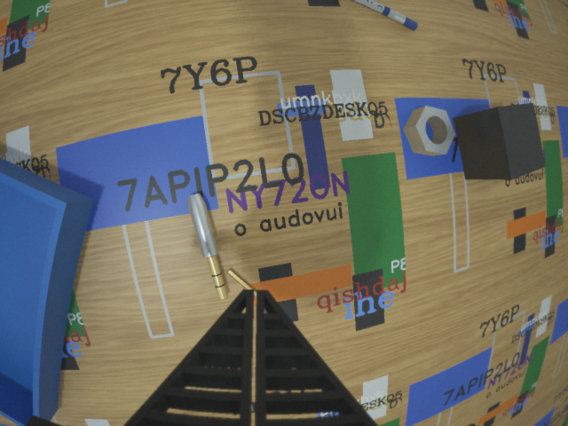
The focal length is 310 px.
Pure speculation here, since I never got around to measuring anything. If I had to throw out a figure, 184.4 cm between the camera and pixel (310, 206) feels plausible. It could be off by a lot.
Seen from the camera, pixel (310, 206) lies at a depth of 20.1 cm.
